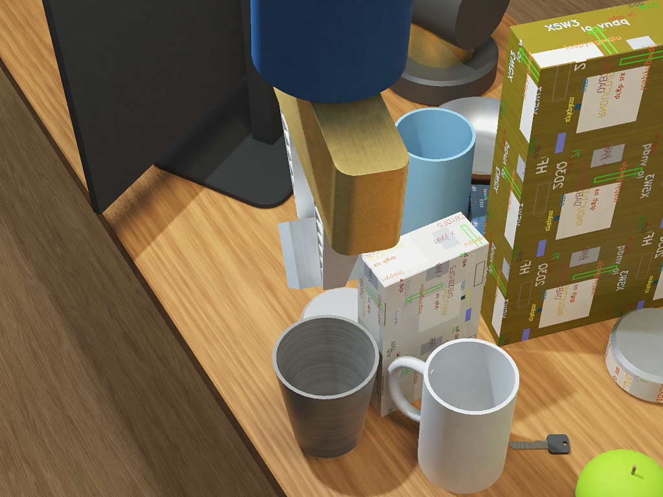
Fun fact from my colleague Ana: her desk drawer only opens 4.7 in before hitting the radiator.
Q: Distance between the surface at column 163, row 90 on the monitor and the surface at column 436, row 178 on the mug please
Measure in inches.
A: Roughly 10.4 in
